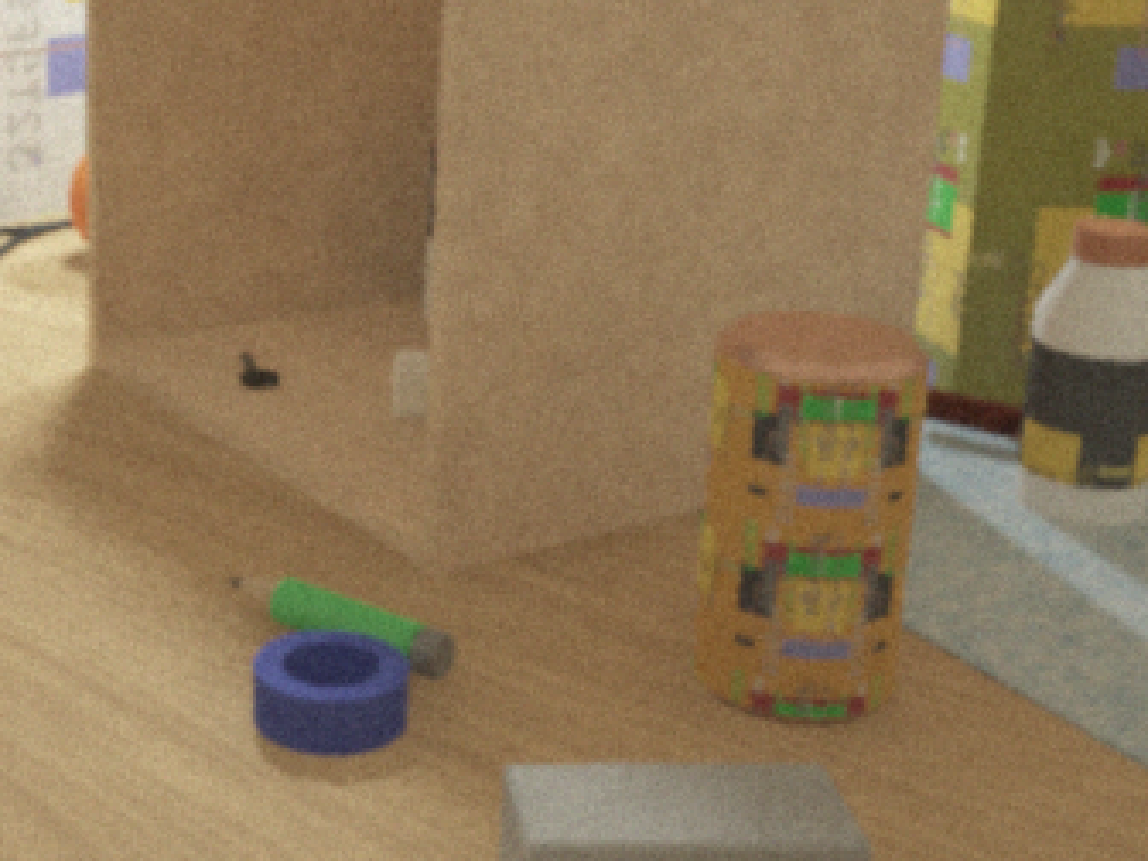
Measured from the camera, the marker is 689mm away.
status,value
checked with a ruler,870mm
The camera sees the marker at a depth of 870mm.
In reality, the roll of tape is 60mm wide.
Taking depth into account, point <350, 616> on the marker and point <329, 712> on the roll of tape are 89mm apart.
